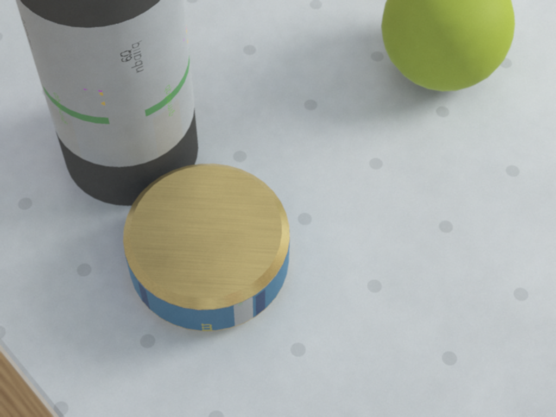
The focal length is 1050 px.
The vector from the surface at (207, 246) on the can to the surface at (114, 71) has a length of 4 inches.
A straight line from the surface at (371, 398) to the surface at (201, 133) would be 7.2 inches long.
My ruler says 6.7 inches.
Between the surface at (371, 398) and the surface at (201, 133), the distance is 6.7 inches.
